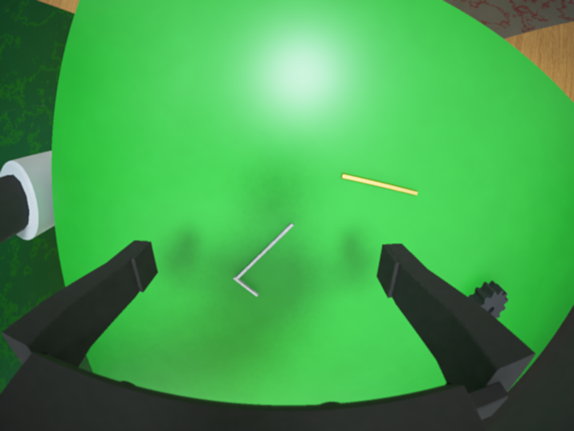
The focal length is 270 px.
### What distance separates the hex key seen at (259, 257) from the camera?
207 millimetres

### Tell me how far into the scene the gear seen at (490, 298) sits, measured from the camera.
203 millimetres

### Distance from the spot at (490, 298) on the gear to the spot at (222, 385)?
319 millimetres

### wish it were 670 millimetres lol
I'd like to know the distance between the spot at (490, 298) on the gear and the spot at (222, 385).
319 millimetres

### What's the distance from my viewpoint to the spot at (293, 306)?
227 millimetres

